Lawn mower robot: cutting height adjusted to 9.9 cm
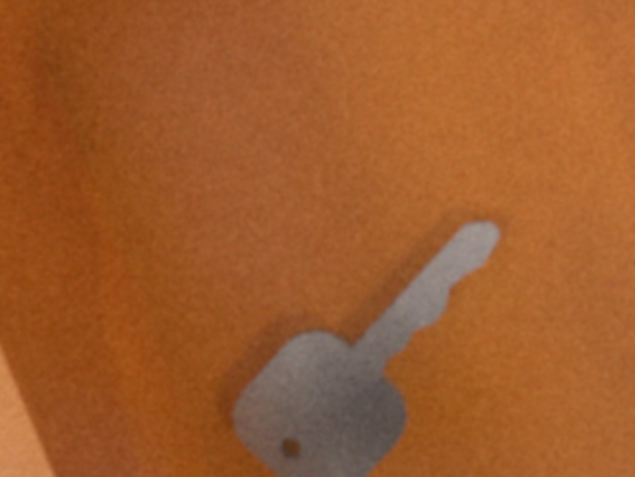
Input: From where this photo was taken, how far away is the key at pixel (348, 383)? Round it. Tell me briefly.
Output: Around 18 cm.
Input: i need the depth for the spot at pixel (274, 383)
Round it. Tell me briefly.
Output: That's 18 cm.
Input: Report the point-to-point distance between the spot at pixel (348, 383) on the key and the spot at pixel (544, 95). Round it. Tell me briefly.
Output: About 6 cm apart.
